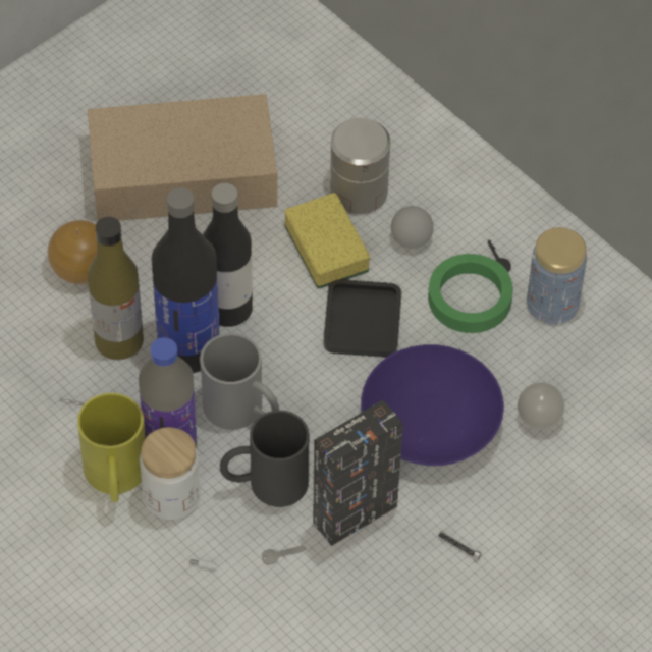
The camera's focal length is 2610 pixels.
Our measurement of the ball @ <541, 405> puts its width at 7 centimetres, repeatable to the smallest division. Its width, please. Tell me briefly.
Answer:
7 centimetres
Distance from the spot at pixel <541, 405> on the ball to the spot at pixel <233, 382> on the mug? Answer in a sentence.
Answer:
It comes to 46 centimetres.
